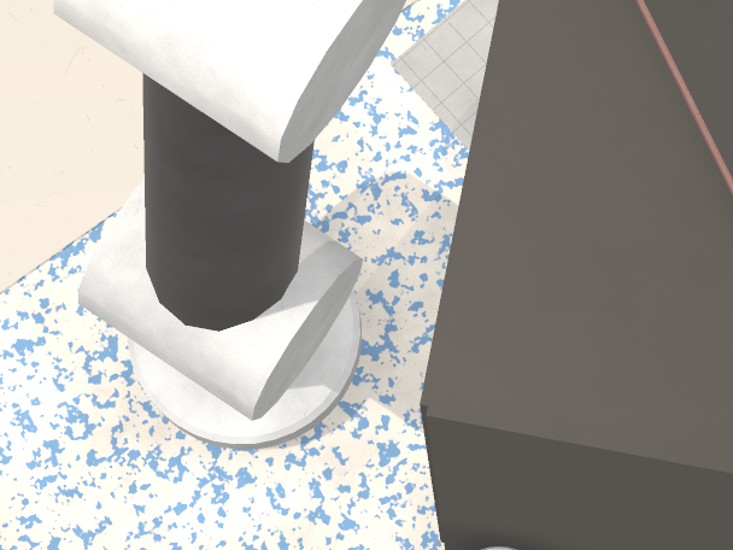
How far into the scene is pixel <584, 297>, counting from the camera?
about 4.1 feet
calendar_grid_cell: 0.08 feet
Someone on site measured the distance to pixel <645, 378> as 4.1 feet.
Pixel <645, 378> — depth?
4.1 feet
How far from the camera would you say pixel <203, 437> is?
about 6.1 feet
